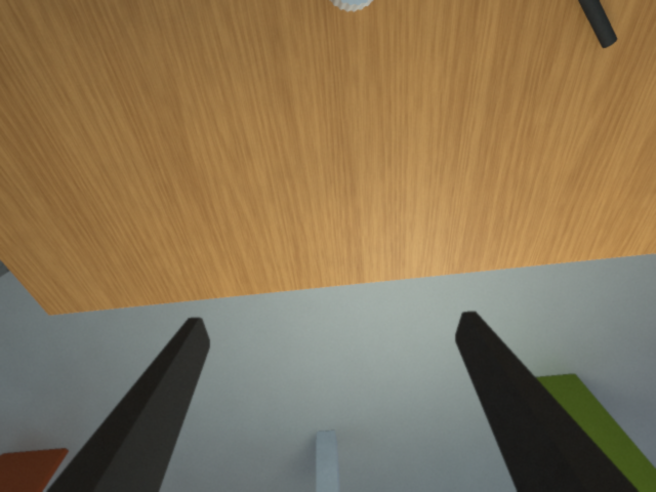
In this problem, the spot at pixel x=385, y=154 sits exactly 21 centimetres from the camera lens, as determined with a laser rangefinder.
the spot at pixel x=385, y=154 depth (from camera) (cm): 21
